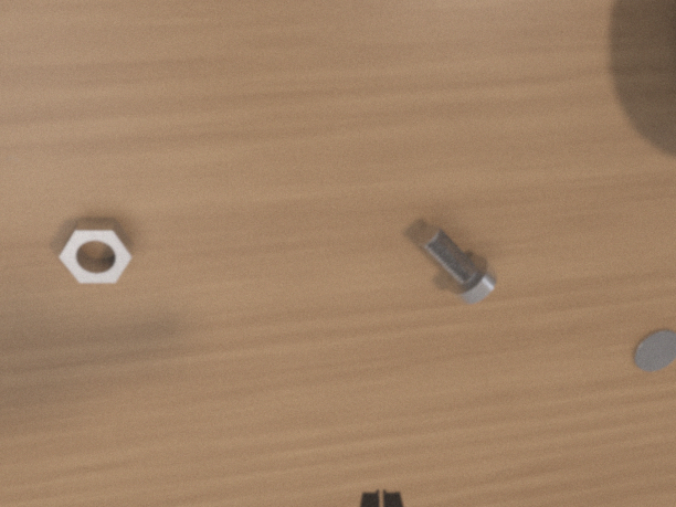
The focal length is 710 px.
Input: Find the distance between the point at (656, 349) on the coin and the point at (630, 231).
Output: about 5.4 centimetres
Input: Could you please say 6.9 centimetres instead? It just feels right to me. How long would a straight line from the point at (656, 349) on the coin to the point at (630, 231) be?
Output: about 5.4 centimetres
